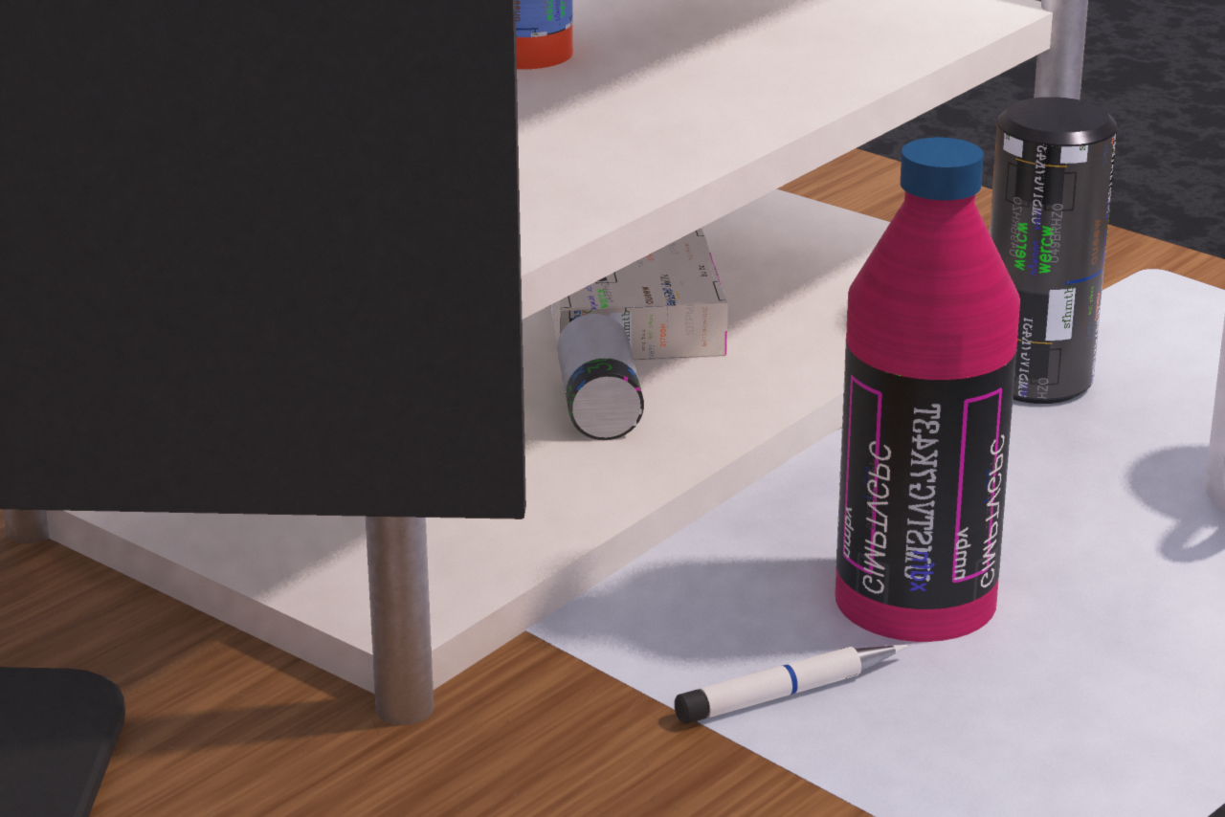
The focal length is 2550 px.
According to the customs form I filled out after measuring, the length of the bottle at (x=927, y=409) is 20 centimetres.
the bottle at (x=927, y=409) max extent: 20 centimetres
